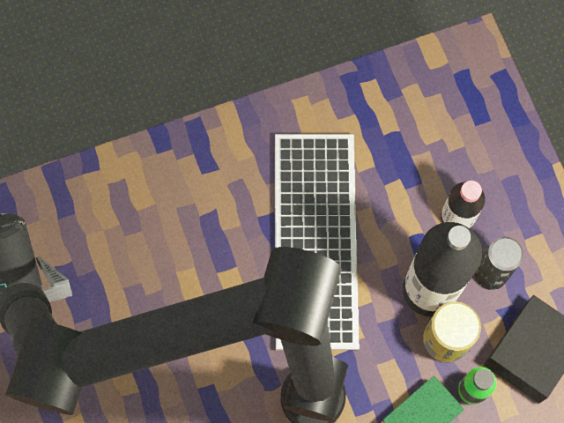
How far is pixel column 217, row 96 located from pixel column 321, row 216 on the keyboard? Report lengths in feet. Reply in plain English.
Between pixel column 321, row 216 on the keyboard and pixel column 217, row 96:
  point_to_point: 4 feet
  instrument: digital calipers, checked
It comes to 4 feet.

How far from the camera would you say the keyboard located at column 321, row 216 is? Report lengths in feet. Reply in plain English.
7.9 feet.

